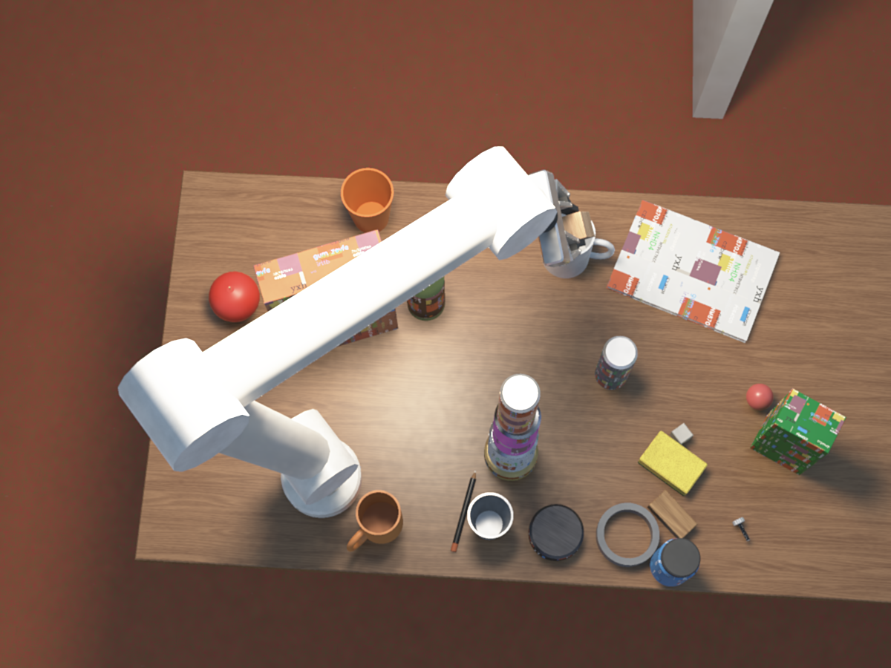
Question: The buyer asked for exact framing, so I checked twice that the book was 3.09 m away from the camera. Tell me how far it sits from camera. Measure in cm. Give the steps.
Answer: Distance from the camera = 309.0 cm (your figure)
Answer: 309.0 cm
